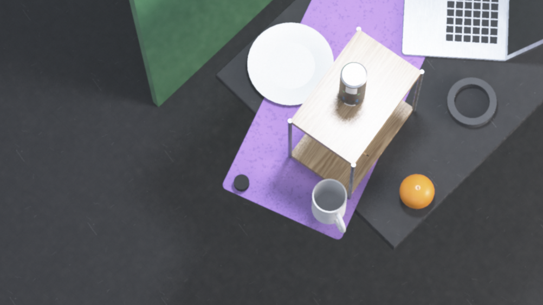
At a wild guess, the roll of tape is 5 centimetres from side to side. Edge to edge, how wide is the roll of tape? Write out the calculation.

Distance from the camera: about 417.3 cm
Opposite edges: (447, 96), (495, 108)
Size in pixels = sqrt((495 - 447)^2 + (108 - 96)^2) = 49 px
Focal length: about 1960 px
True size = distance from the camera * size in pixels / focal length = 417.3 * 49 / 1960 = 10.4 cm
